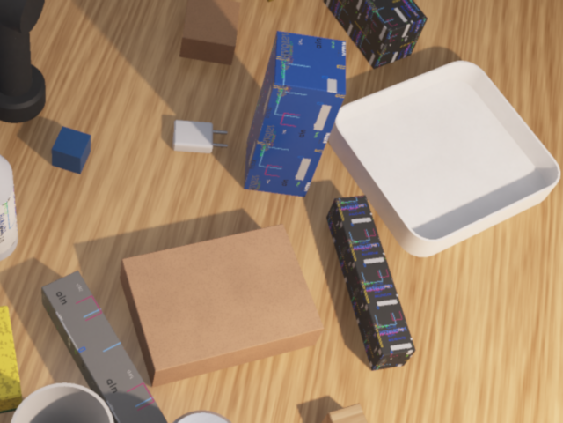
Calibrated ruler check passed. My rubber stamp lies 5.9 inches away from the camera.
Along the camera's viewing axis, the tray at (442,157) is 47.7 inches out.
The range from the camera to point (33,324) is 39.5 inches.
